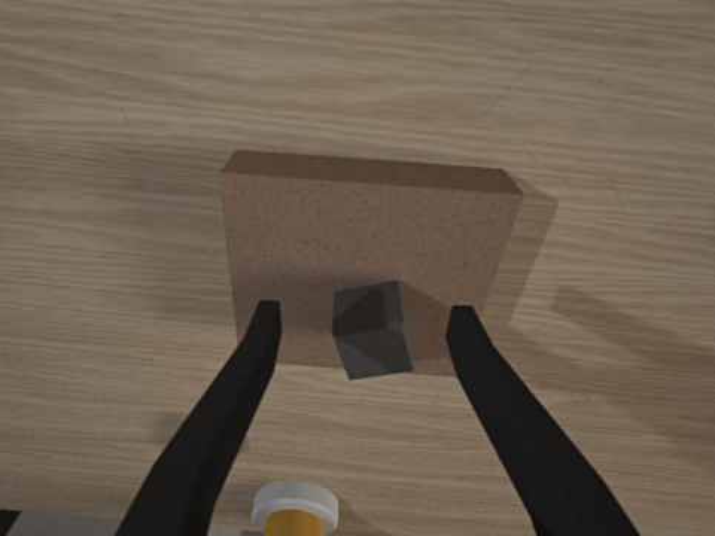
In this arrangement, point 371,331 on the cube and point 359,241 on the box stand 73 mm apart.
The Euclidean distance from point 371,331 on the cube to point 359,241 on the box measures 73 mm.
